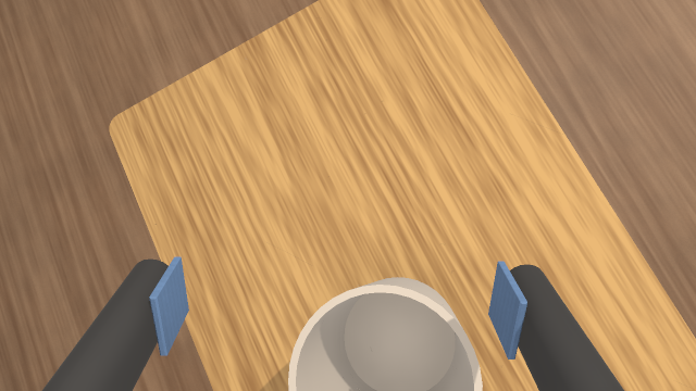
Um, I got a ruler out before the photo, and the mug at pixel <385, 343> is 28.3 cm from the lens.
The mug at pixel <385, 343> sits 28.3 cm from the camera.
